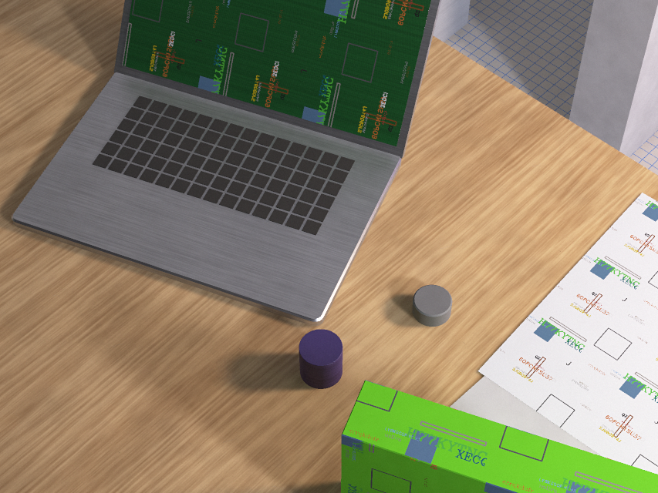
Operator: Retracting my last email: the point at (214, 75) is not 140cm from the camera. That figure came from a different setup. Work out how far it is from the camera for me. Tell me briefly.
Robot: Maybe 142.9cm.
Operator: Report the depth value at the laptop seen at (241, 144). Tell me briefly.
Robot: About 139.7cm.
